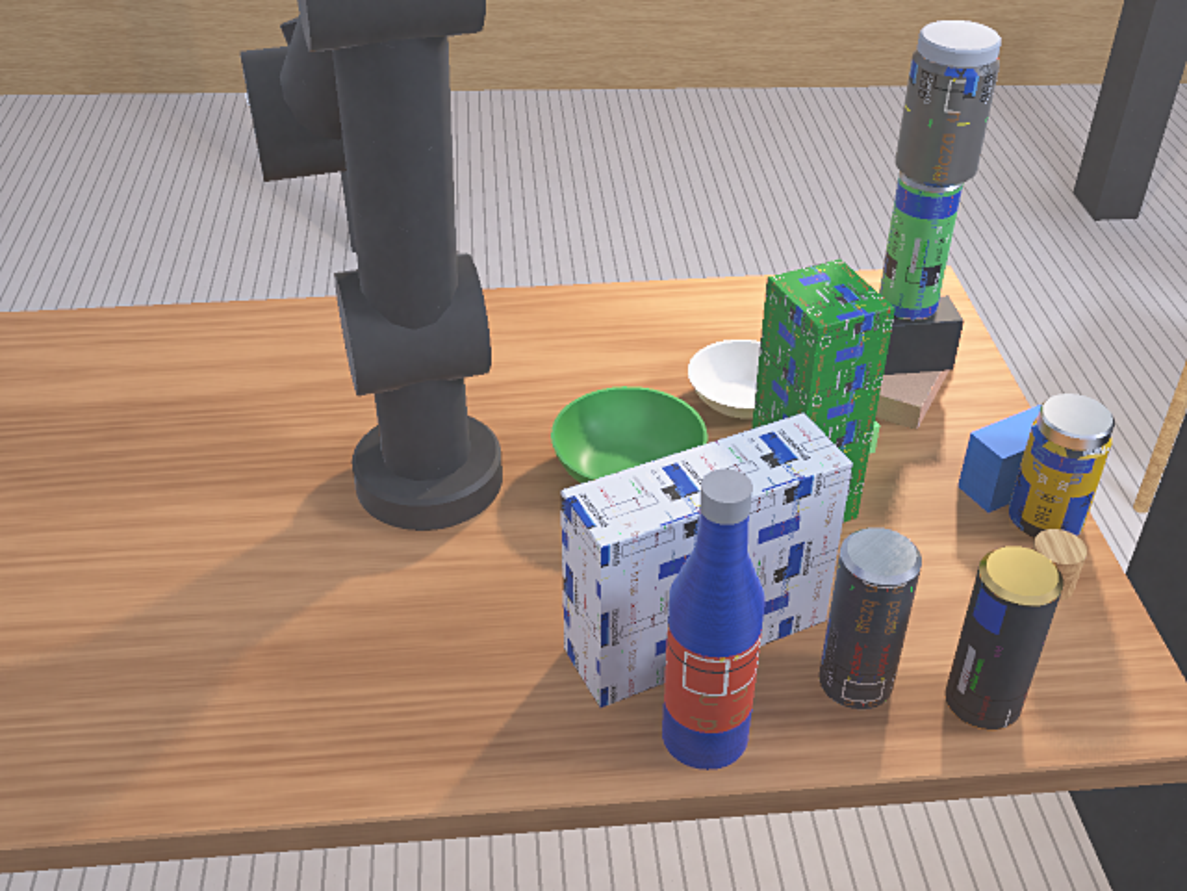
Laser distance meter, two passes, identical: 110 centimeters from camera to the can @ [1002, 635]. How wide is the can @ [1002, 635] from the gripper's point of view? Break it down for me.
Depth = 110.0 cm (given)
Edges: (963, 625), (1040, 651)
Size in the image = √((1040 − 963)² + (651 − 625)²) = 81 px
Focal length ≈ 1280 px
Physical size = depth × size in the image / focal length = 110.0 × 81 / 1280 = 7.0 cm
